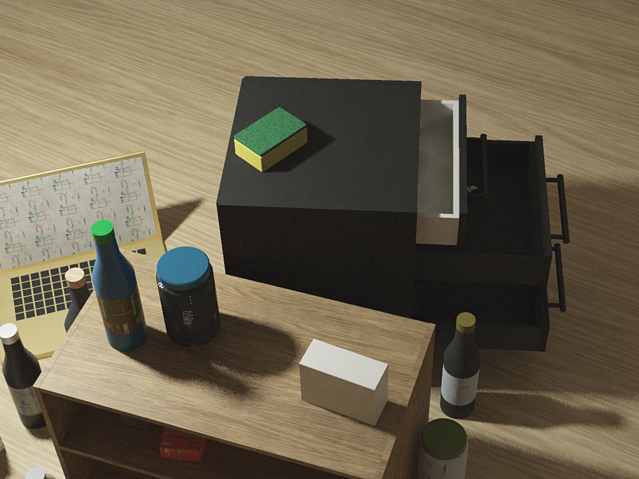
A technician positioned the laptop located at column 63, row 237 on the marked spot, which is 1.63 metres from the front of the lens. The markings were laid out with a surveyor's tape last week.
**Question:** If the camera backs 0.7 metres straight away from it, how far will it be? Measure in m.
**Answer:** 2.33 metres

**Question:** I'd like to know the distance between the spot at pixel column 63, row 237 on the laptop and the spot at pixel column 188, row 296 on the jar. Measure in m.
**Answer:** 0.51 metres

